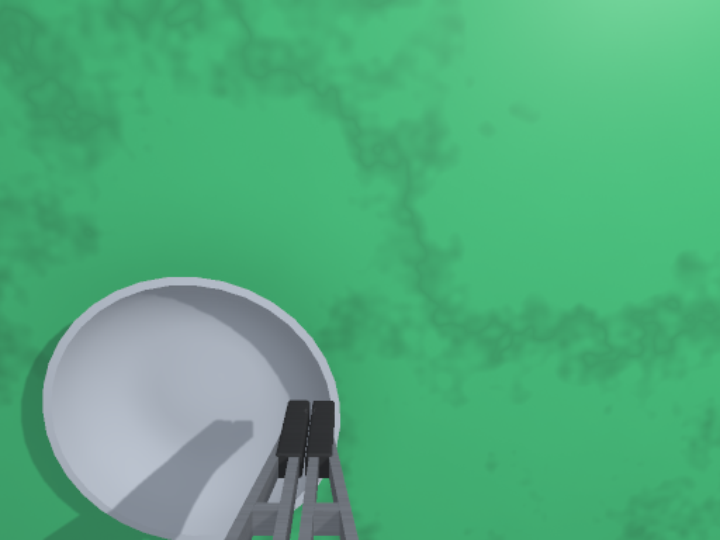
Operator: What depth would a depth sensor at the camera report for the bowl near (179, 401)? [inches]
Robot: 8.2
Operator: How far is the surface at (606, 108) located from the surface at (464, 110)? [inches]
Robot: 2.1
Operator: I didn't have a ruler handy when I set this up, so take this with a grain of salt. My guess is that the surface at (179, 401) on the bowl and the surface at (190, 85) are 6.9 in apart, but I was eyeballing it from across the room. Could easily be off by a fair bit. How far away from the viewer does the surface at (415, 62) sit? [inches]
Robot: 7.2
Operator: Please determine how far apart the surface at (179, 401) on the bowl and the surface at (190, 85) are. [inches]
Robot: 4.8
